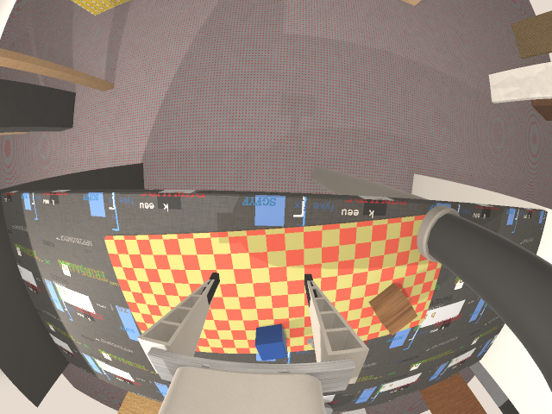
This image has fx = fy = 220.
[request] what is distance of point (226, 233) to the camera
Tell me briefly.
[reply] 27.2 cm or so.
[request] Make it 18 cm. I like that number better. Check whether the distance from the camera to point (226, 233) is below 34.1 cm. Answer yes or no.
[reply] Yes.
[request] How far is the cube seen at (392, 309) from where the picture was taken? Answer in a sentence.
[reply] It's roughly 26 cm from the lens.
